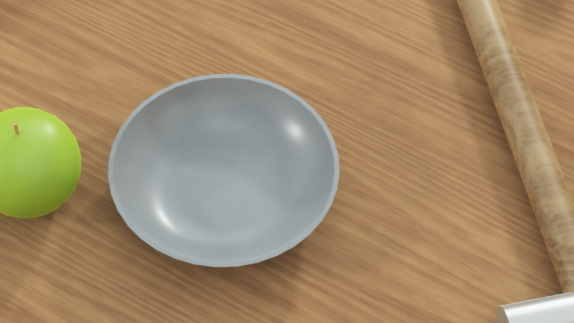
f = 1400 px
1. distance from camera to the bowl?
about 0.894 m
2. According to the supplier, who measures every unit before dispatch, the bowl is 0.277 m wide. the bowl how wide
0.277 m
